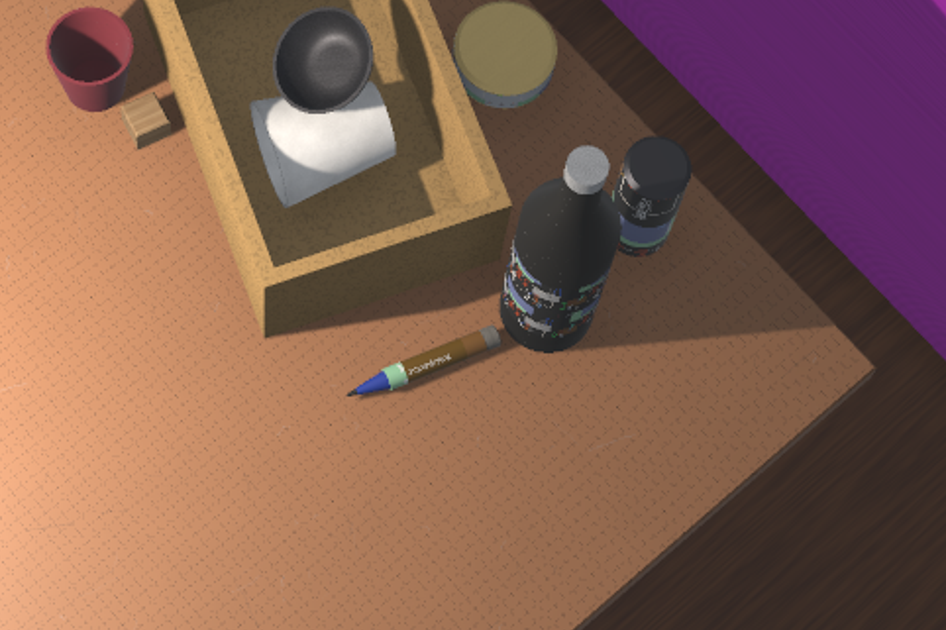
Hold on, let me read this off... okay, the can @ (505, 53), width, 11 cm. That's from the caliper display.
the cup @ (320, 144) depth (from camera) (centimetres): 269
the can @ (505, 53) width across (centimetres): 11
